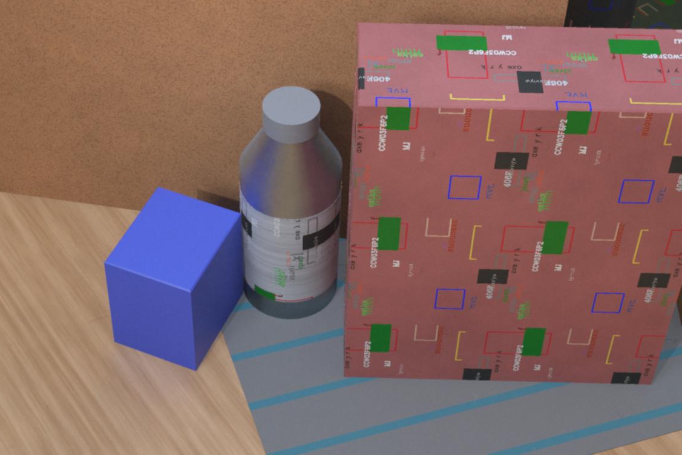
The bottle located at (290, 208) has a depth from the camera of 74.9 cm.
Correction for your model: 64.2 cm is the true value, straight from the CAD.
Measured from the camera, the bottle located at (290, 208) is 64.2 cm away.
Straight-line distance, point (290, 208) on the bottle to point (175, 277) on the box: 6 cm.
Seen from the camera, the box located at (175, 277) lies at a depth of 63.8 cm.
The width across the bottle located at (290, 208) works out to 4.6 cm.
